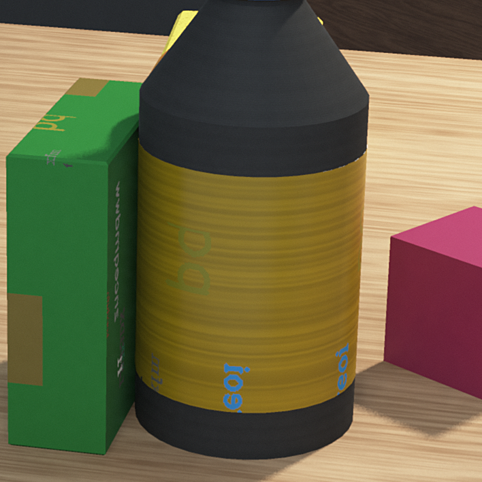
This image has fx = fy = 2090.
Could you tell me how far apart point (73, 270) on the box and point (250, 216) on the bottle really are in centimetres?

5.2 cm.

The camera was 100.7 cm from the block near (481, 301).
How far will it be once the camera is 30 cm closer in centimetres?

70.7 cm.

